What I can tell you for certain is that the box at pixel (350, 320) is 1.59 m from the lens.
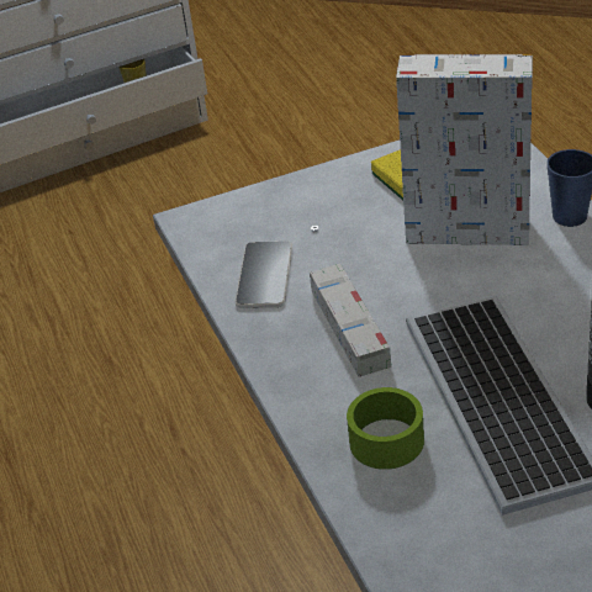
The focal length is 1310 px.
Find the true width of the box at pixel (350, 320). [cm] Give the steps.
Distance from the camera = 159.0 cm (from the question)
Endpoints: (332, 329), (366, 310)
Apparent size = sqrt((366 - 332)**2 + (329 - 310)**2) = 39 px
True size = distance from the camera * apparent size / focal length = 159.0 * 39 / 1310 = 4.7 cm
